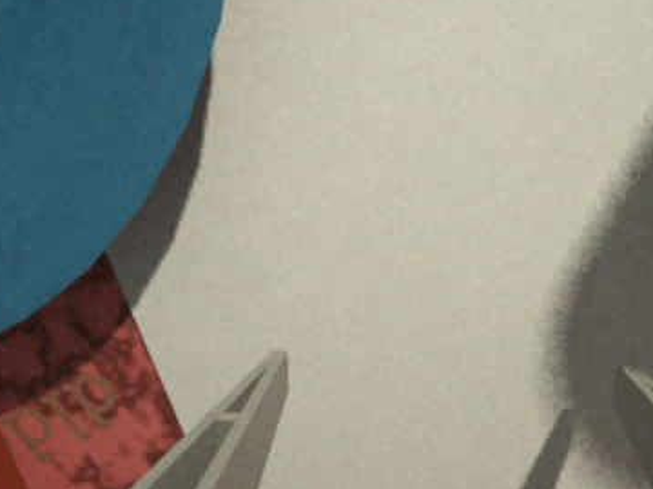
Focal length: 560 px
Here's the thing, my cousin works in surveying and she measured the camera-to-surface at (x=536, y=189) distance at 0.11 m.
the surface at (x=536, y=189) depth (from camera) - 0.11 m
